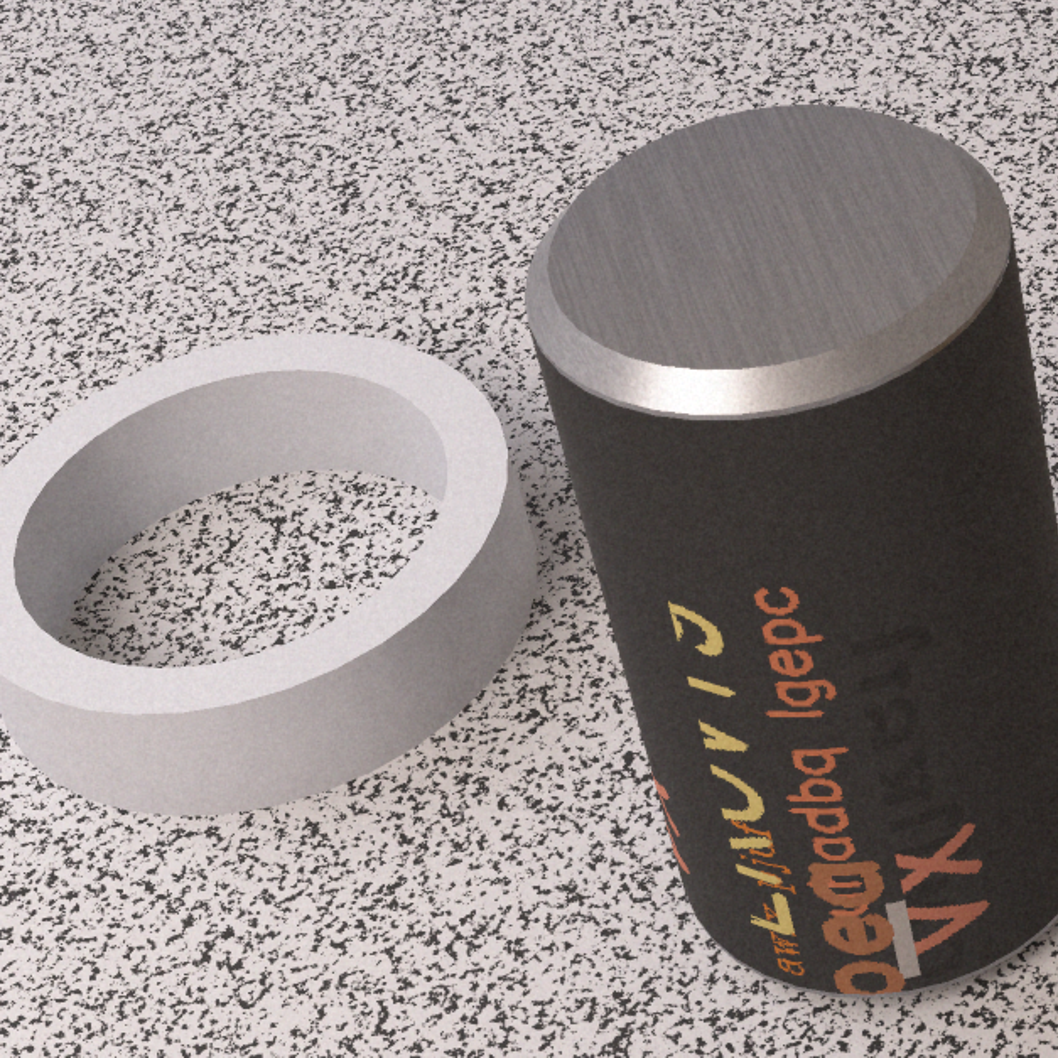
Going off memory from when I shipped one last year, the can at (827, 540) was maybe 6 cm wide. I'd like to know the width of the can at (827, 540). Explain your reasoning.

Depth ≈ 46.1 cm
Endpoints: (602, 590), (1054, 514)
Span in pixels = √((1054 - 602)² + (590 - 514)²) = 458 px
Focal length ≈ 3320 px
Real span = depth · span in pixels / focal length = 46.1 · 458 / 3320 = 6.4 cm
